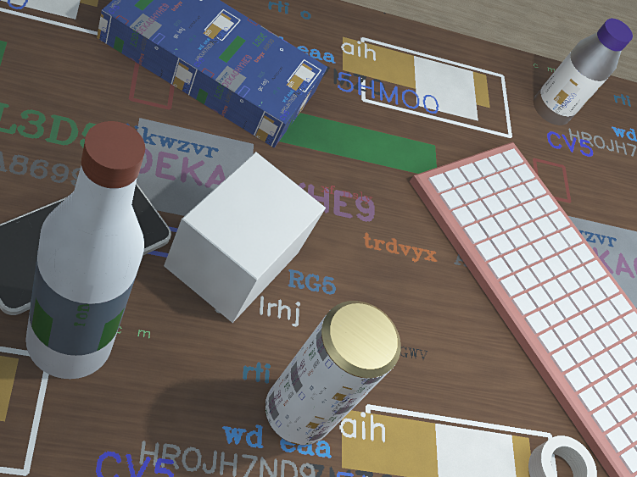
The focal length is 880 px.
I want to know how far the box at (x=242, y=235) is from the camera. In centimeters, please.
I'd estimate 63.1 cm.

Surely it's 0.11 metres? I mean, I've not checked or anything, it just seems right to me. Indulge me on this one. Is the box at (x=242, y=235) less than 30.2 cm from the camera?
no

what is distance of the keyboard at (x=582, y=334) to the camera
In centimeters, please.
76 cm.

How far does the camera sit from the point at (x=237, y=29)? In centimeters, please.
About 78.9 cm from the camera.

